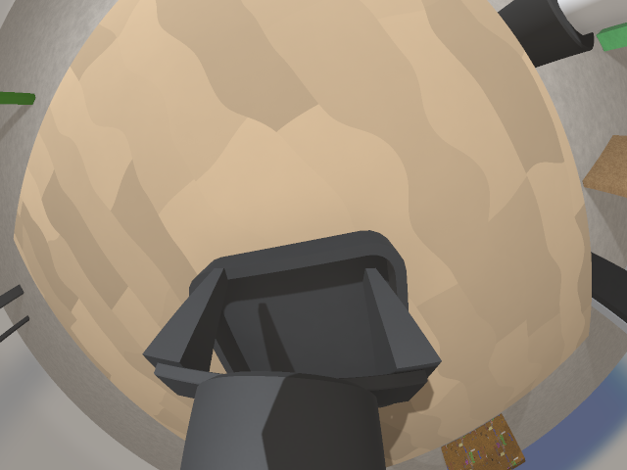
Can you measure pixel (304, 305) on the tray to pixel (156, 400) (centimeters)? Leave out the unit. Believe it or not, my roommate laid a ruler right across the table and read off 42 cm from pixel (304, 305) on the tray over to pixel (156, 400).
42
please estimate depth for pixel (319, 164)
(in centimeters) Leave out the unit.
22.1
